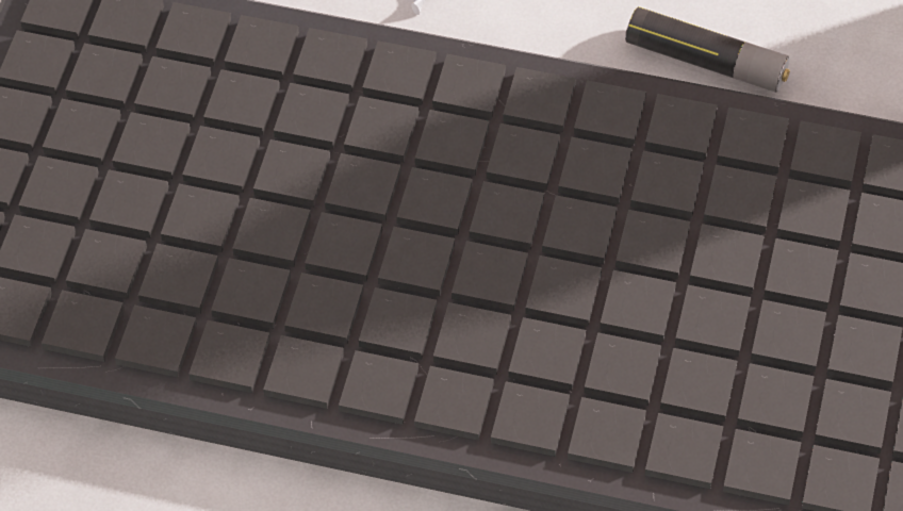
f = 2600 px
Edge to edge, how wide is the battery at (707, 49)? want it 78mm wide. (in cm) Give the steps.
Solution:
Depth ~ 70.4 cm
Edge pixels: (702, 67), (714, 31)
Apparent size = sqrt((714 - 702)**2 + (67 - 31)**2) = 38 px
Real size = depth * apparent size / focal length = 70.4 * 38 / 2600 = 1.0 cm
